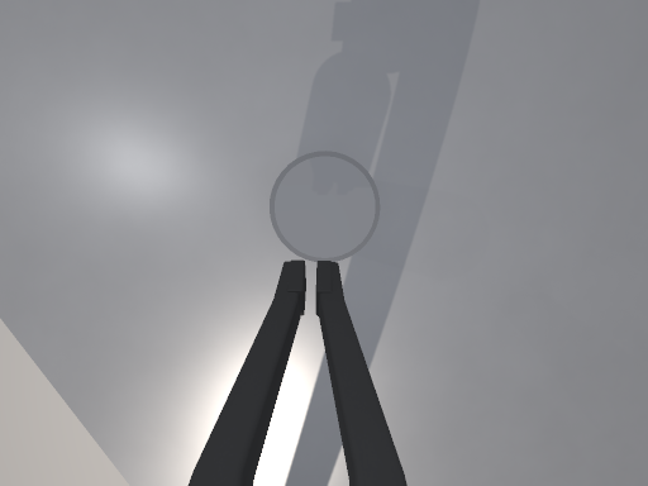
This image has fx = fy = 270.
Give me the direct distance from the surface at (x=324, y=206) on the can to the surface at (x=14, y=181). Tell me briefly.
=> Around 13 inches.
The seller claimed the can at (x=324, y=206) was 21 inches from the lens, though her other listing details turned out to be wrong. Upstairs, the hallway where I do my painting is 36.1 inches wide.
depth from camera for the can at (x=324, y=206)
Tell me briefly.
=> 7 inches from the camera.
